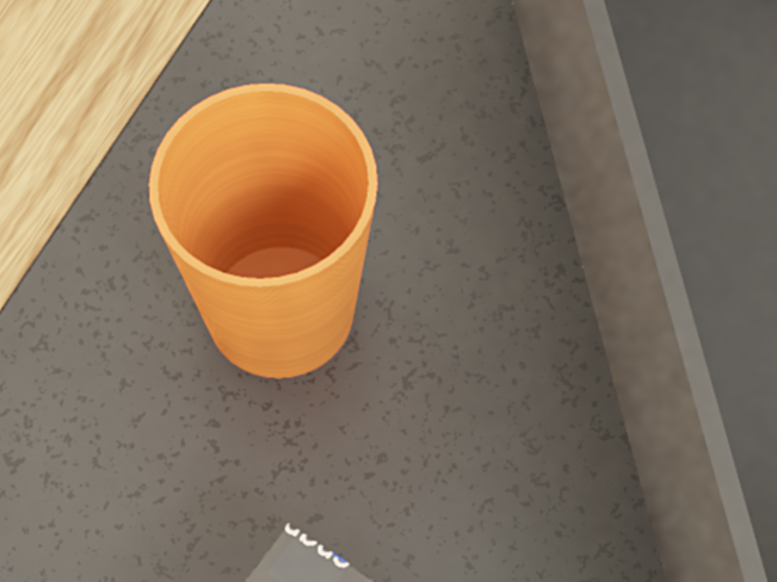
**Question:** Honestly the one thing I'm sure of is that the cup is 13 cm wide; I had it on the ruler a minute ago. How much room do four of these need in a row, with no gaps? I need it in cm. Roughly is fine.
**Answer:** 52

